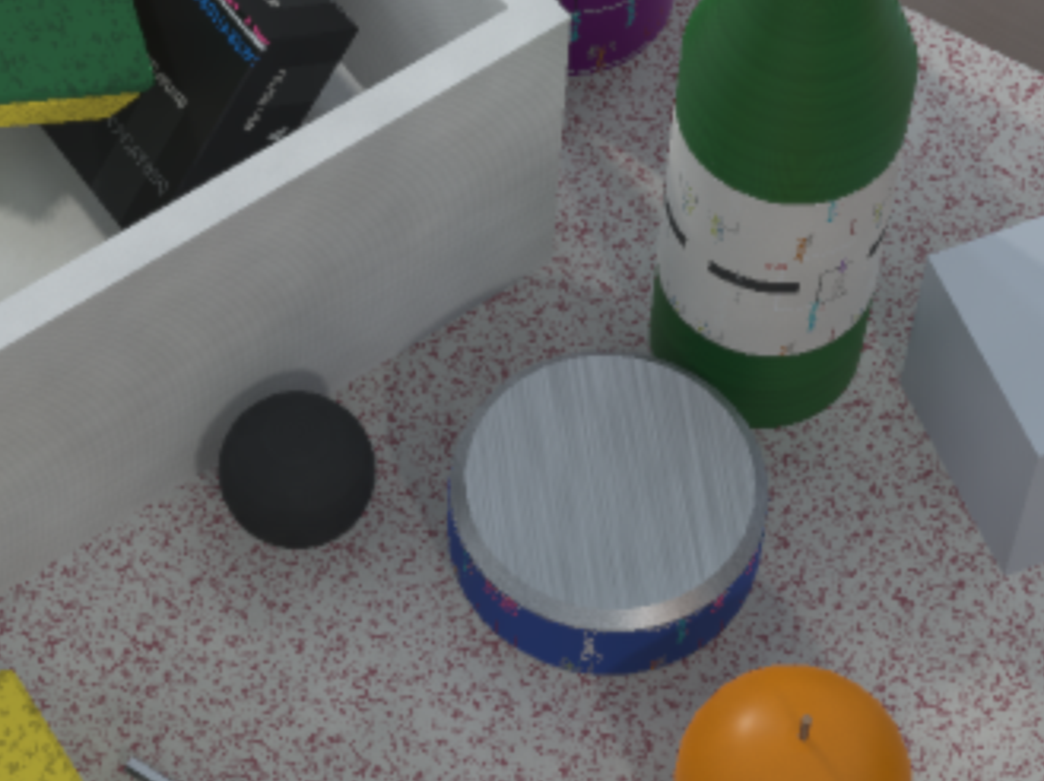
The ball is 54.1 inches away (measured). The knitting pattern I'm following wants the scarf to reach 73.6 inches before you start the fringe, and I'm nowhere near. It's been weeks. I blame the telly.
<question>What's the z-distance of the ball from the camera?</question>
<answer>That's 54.1 inches.</answer>
